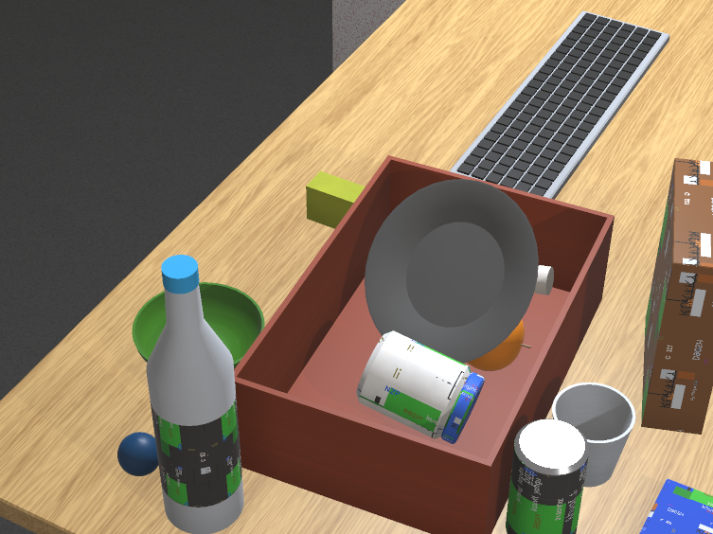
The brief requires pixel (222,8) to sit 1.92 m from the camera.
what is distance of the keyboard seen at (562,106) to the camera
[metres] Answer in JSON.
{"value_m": 1.85}
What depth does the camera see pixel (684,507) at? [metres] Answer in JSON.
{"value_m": 1.34}
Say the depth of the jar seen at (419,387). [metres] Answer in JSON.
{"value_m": 1.39}
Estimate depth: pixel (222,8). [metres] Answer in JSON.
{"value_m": 3.79}
